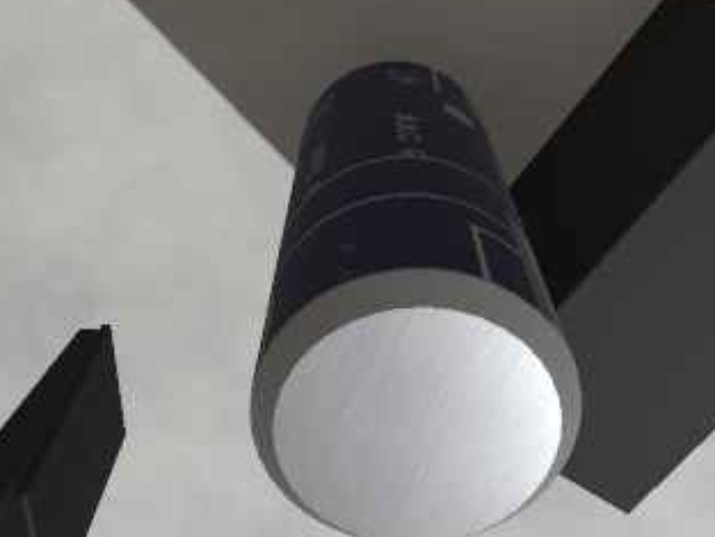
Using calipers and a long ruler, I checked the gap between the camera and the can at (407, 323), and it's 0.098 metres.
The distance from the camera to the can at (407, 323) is 0.098 metres.
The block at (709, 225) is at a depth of 0.141 metres.
